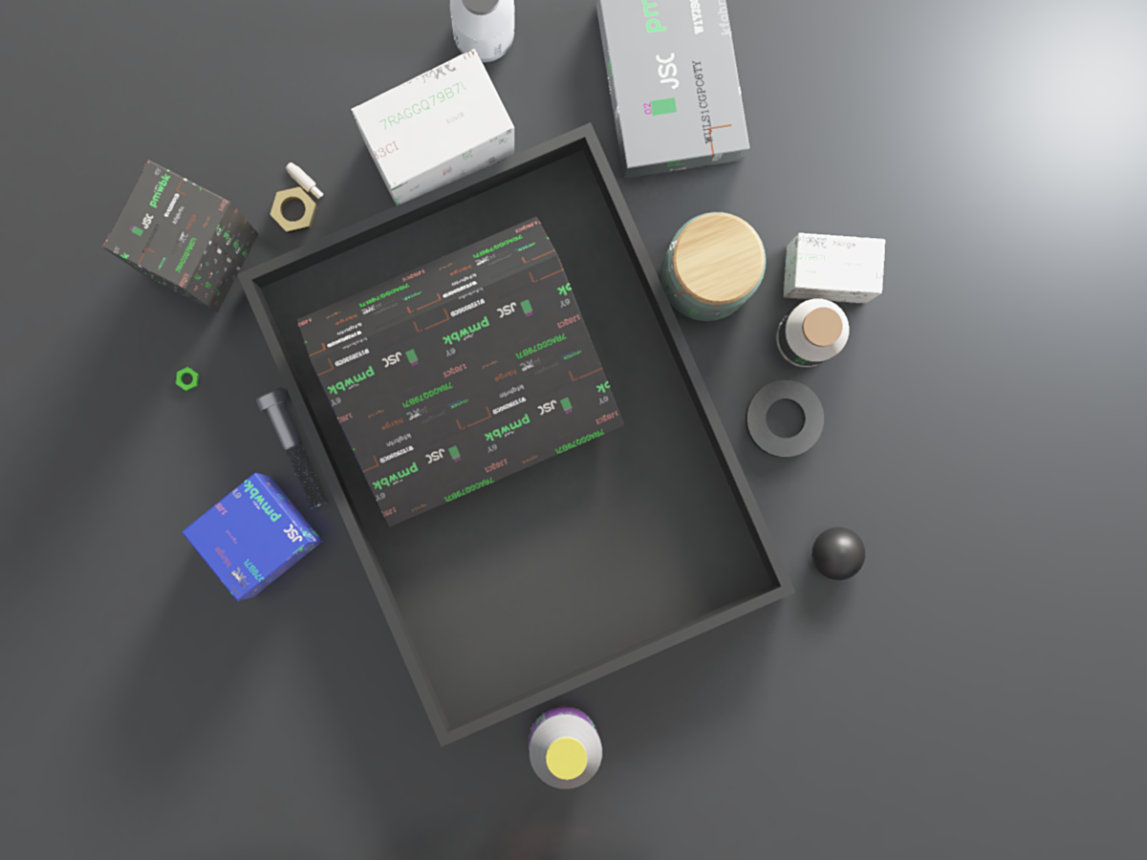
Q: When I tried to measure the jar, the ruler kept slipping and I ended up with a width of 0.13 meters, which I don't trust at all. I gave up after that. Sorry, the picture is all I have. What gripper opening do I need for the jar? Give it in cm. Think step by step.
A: Distance: about 197.4 cm
Opposite edges: (677, 232), (746, 300)
Size in pixels = sqrt((746 - 677)^2 + (300 - 232)^2) = 97 px
Focal length: about 2610 px
True size = distance * size in pixels / focal length = 197.4 * 97 / 2610 = 7.3 cm
